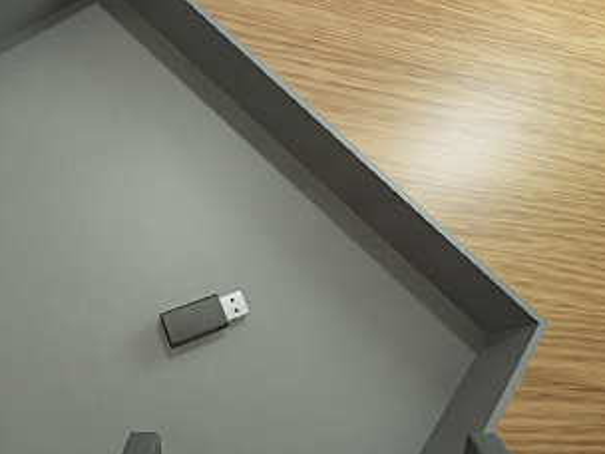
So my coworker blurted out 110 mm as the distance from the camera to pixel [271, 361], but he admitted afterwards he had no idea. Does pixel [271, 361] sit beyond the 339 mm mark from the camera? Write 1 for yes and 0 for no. 0
